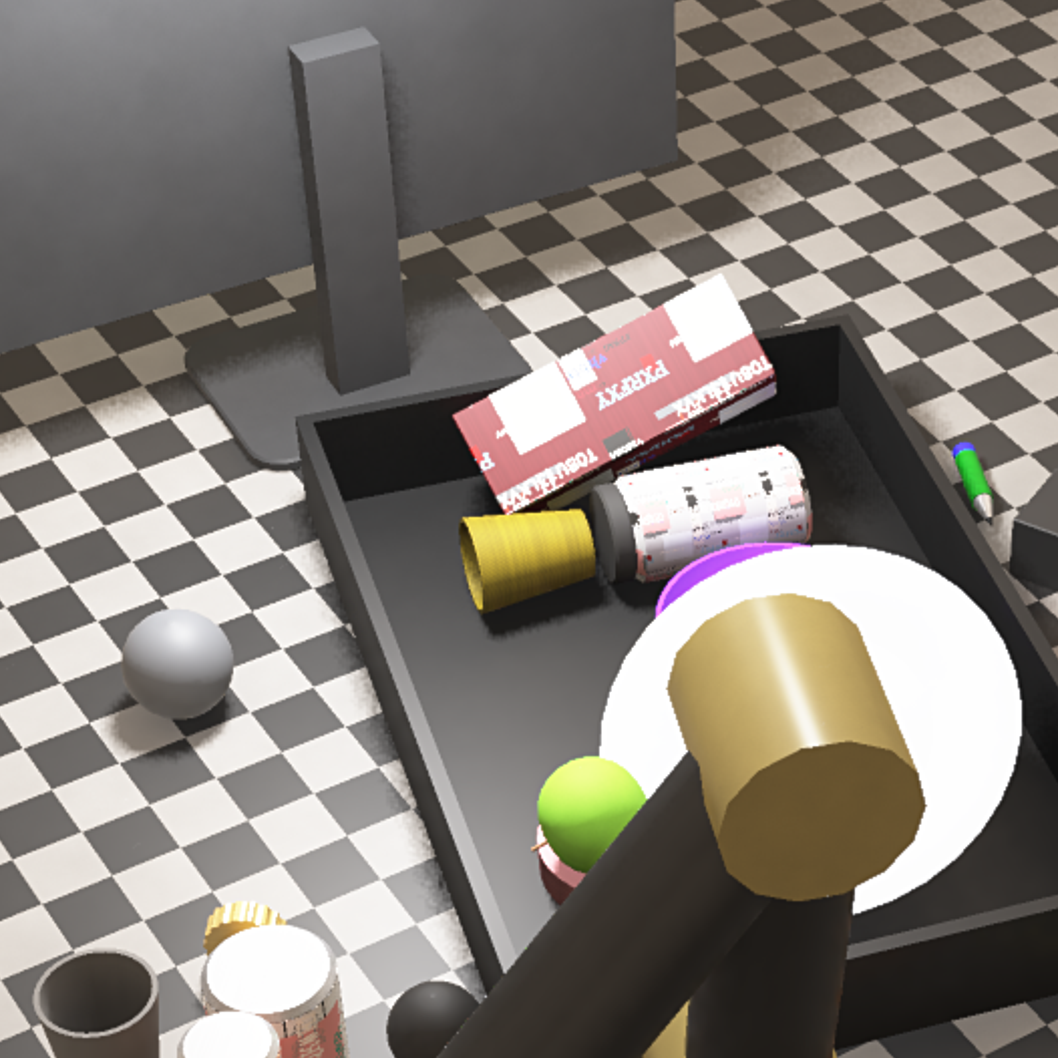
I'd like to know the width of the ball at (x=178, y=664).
0.07 m
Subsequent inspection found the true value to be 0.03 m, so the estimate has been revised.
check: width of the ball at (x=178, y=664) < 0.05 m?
yes
